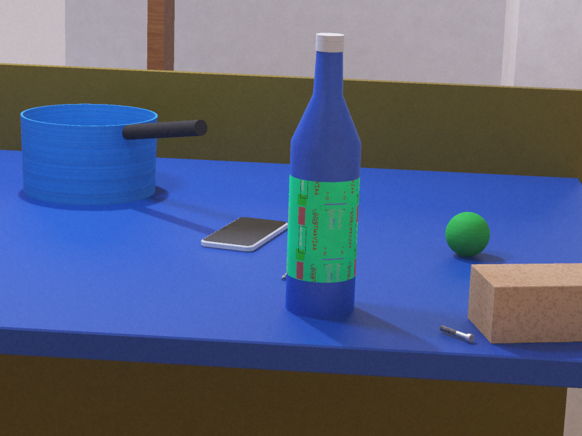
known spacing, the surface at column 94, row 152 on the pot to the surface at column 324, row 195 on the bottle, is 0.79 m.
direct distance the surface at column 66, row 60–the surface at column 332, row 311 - 7.73 m
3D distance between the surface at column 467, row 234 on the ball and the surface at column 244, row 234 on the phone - 0.39 m
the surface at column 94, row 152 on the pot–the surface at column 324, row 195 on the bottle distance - 0.79 m
